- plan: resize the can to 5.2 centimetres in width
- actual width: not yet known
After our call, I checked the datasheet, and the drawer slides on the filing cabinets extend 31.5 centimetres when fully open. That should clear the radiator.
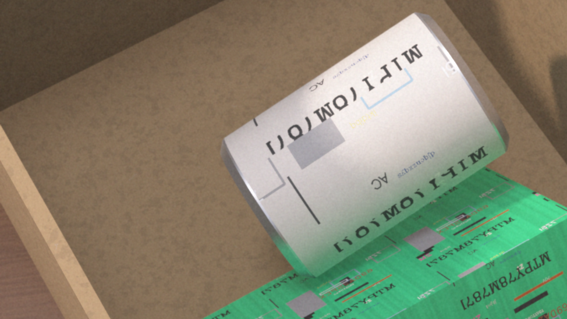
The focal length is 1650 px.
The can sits 69.5 centimetres from the camera.
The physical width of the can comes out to 7.3 centimetres.
